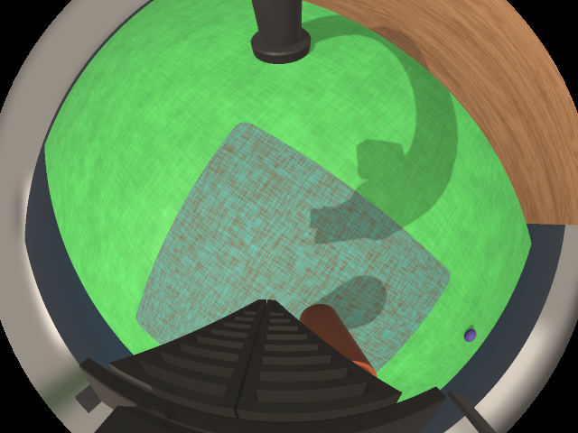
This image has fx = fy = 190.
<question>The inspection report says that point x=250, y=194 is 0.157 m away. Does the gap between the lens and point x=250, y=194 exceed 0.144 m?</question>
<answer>yes</answer>
